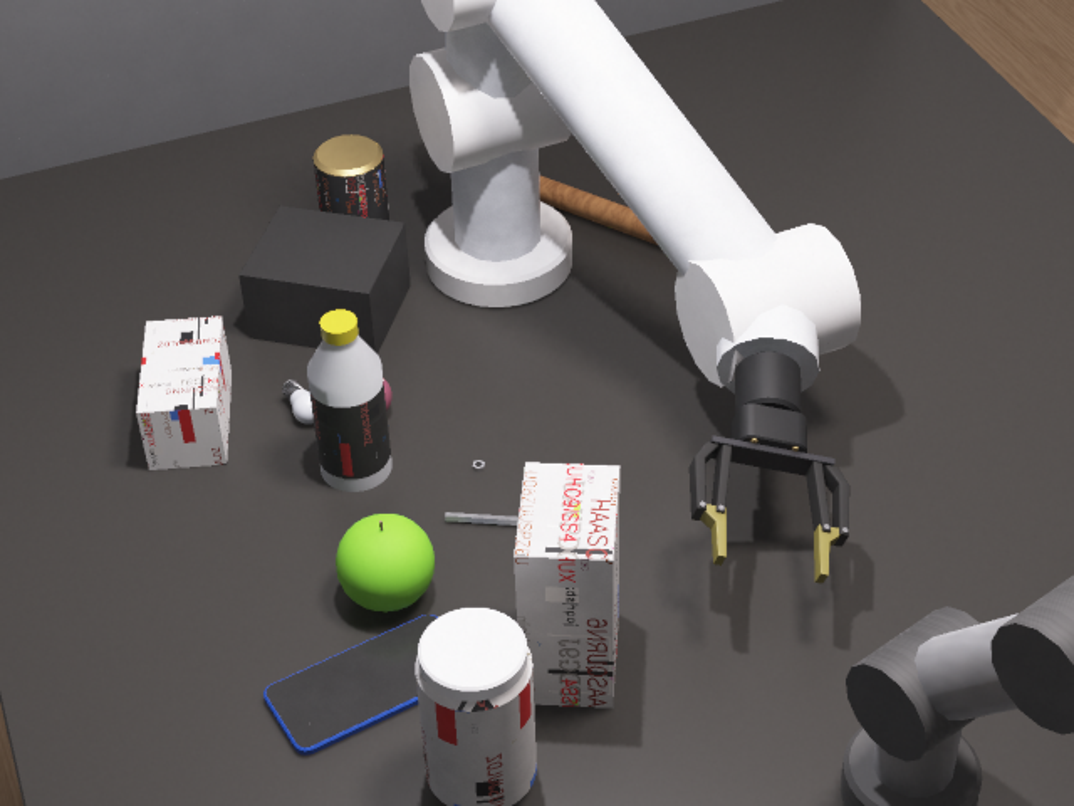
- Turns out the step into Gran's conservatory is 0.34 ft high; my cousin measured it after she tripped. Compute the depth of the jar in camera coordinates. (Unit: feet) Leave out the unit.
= 4.3
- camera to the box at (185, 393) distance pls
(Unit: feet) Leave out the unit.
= 5.3
